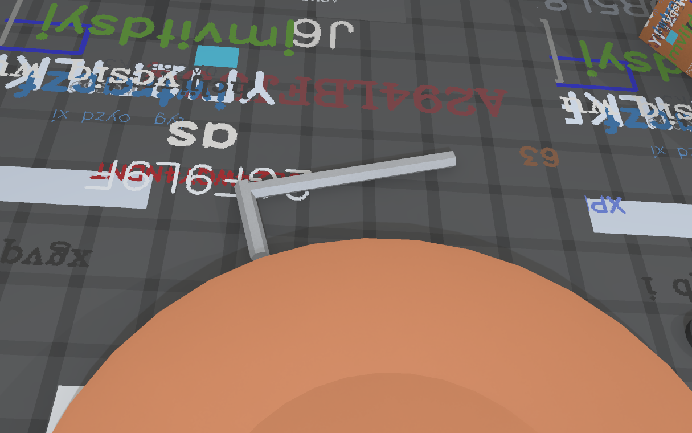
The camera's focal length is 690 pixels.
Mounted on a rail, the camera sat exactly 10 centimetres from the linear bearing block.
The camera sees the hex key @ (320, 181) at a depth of 26 centimetres.
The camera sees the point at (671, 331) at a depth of 24 centimetres.
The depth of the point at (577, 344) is 22 centimetres.
